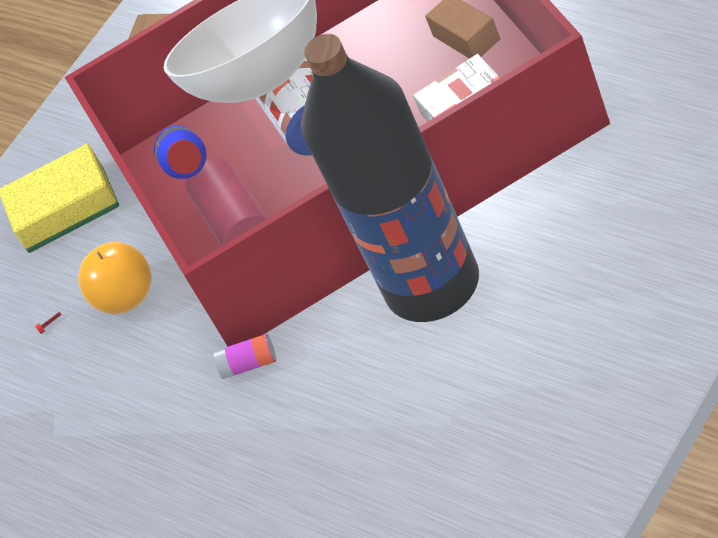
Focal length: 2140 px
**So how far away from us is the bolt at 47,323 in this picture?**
Approximately 6.5 feet.

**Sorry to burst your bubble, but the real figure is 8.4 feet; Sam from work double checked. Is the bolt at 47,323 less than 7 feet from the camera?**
no

